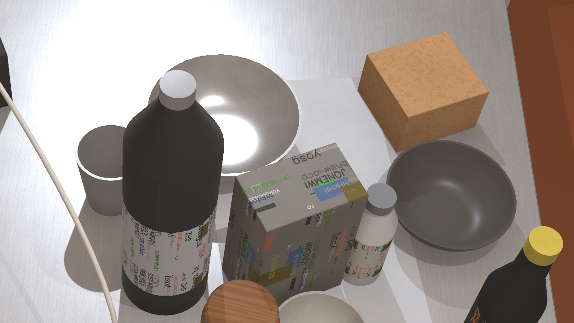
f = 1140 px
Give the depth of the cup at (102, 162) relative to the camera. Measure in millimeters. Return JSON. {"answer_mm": 1214}
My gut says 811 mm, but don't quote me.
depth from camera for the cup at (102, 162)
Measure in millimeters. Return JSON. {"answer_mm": 1214}
